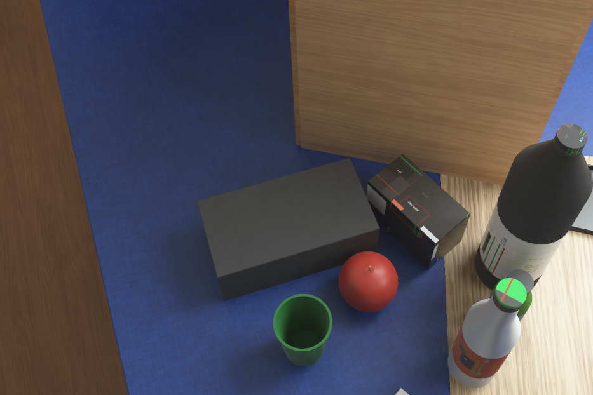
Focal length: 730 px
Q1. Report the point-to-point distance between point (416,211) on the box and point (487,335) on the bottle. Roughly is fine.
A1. 0.21 meters

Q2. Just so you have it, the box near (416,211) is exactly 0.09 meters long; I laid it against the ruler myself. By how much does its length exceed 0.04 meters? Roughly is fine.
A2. 0.05 meters

